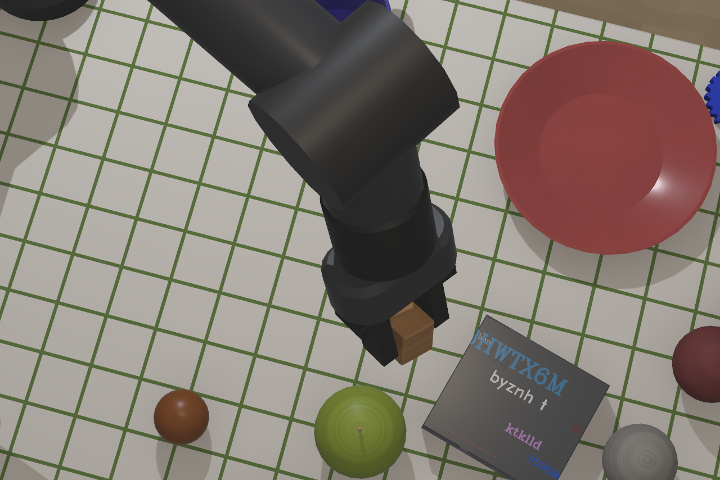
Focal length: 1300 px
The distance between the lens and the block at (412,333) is 89.1 cm.
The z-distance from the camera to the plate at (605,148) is 106.9 cm.
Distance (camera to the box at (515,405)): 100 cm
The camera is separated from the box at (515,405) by 100 cm.
